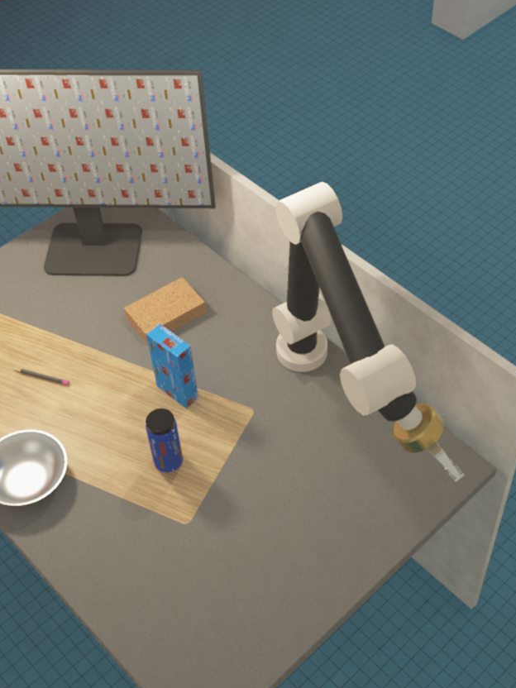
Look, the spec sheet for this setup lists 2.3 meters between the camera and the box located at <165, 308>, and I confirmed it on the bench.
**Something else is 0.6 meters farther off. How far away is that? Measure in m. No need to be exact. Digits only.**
2.9

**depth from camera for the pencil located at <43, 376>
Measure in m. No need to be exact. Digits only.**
2.2

